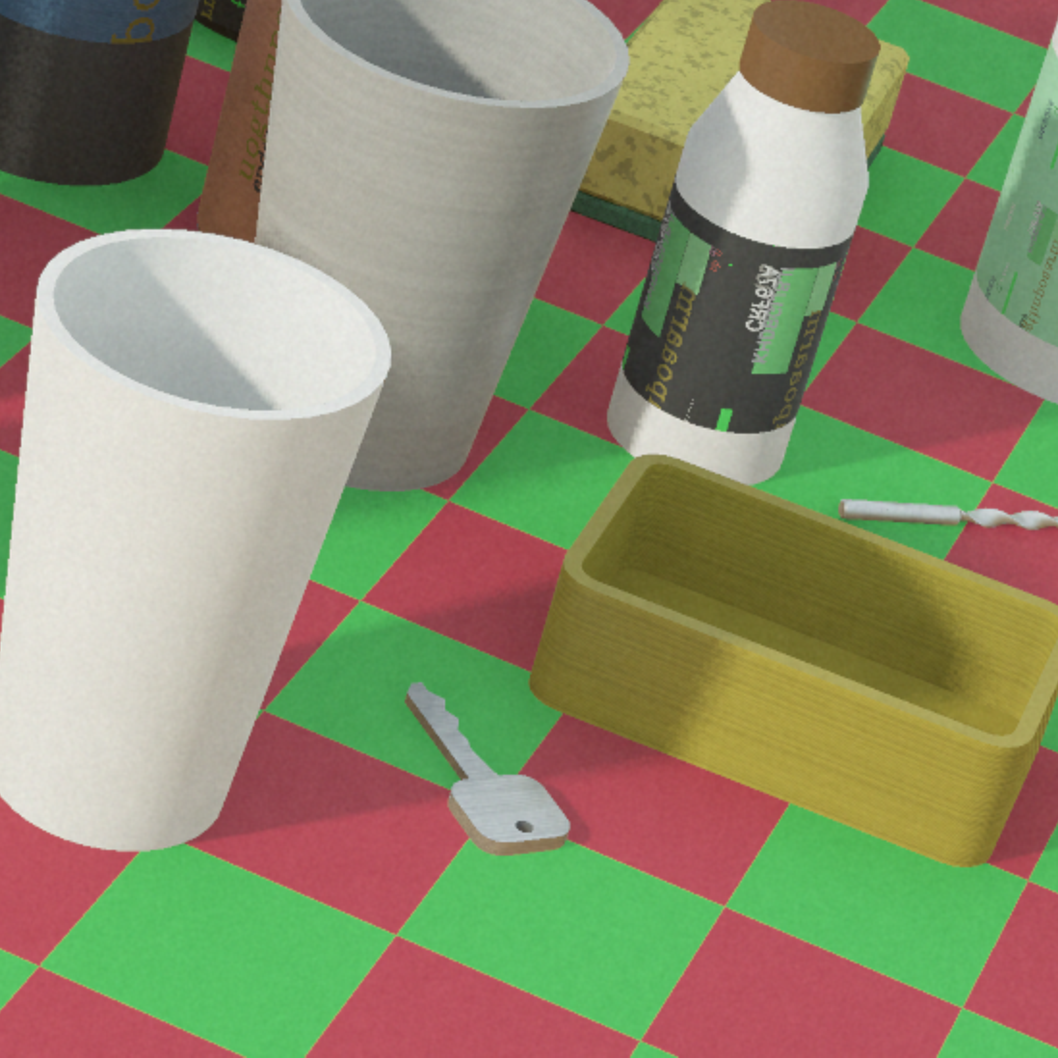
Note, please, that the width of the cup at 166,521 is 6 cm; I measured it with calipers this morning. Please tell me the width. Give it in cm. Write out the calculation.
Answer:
Physical size ≈ 6.0 cm (from the question)
No estimate is needed, so the answer is 6.0 cm.
